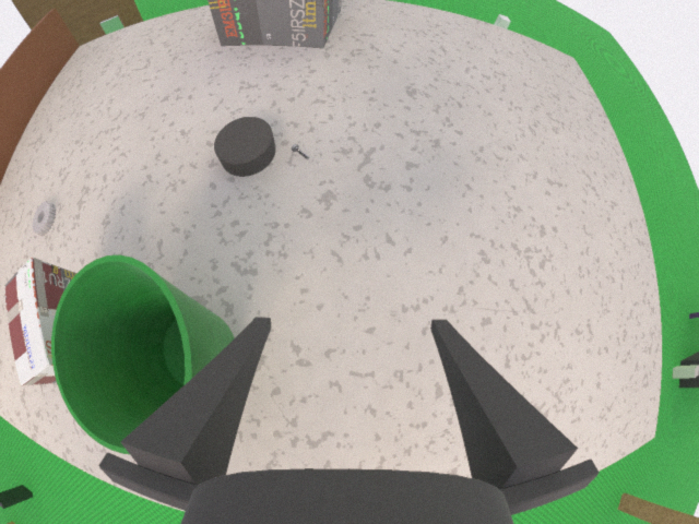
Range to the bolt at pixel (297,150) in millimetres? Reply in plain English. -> Around 230mm.
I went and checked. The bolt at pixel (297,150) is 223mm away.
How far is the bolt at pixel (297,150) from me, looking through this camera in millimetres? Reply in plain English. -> Depth: 223mm.
